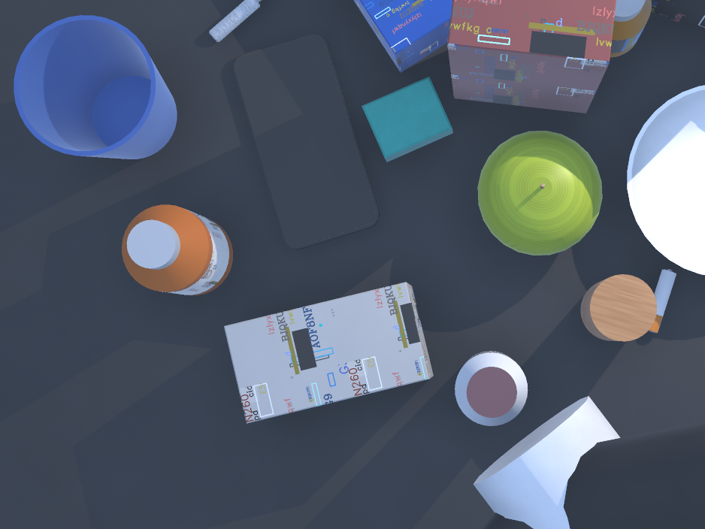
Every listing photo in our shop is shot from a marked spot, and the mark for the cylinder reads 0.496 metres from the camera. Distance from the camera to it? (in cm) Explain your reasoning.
Distance ≈ 49.6 cm (from the question)
There's nothing to calculate: the depth is 49.6 cm.
